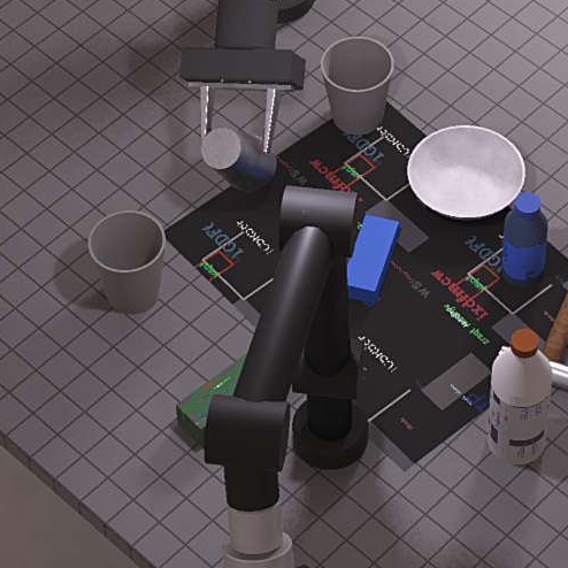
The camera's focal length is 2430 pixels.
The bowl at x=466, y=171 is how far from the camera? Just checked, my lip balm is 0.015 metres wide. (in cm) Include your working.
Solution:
Real size ≈ 14.3 cm
Edges: (408, 172), (524, 172)
Size in the image = 524 - 408 = 116 px
Depth = focal length * real size / size in the image = 2430 * 14.3 / 116 = 299.6 cm
